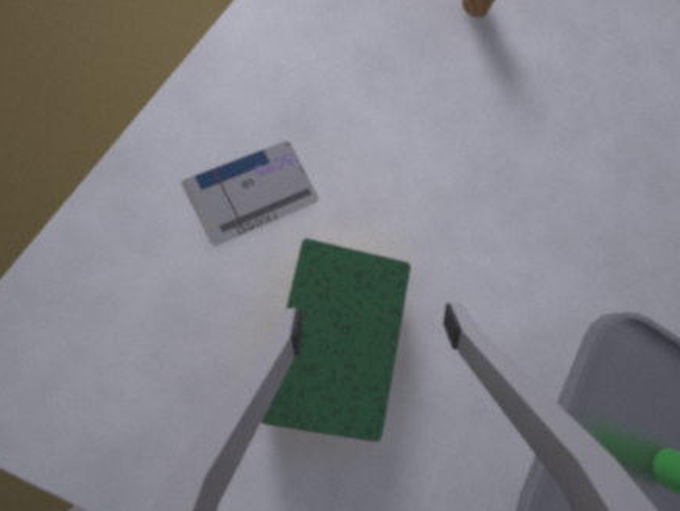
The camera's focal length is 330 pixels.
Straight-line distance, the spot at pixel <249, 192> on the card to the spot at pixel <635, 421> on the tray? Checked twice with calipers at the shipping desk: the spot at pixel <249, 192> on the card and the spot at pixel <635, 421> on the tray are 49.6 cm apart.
49.6 cm

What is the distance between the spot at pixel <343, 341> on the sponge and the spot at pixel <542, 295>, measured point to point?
24.9 cm

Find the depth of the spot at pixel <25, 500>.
115.2 cm

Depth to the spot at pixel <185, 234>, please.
33.7 cm

